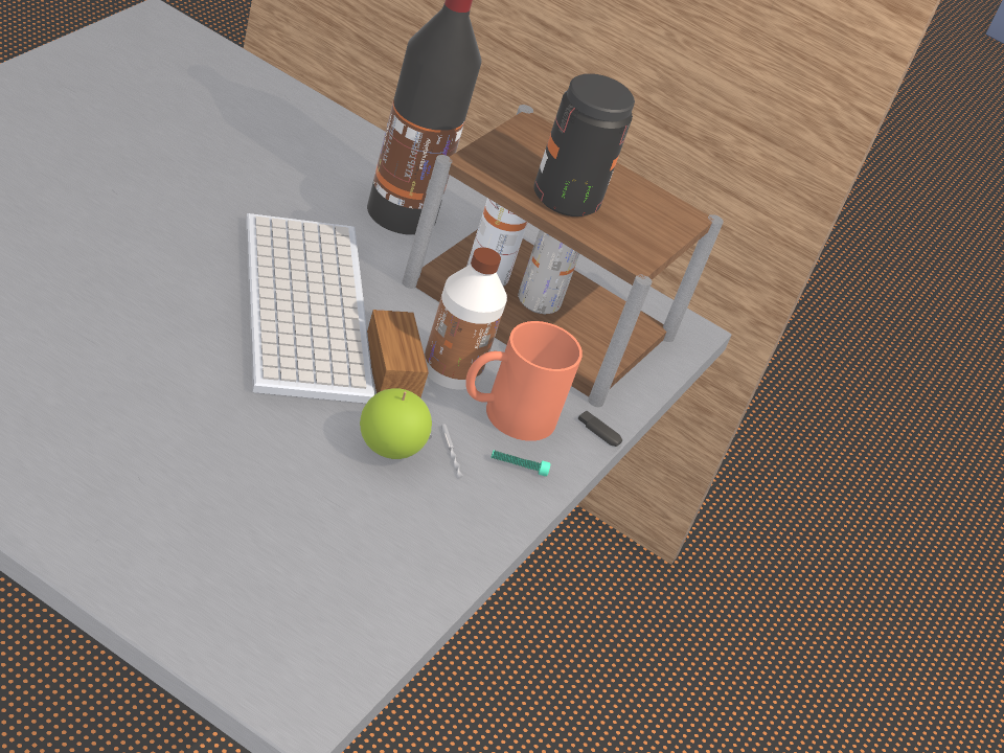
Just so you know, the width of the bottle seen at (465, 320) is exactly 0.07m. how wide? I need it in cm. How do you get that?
Actual size = 7.0 cm, as given
Answer: 7.0 cm
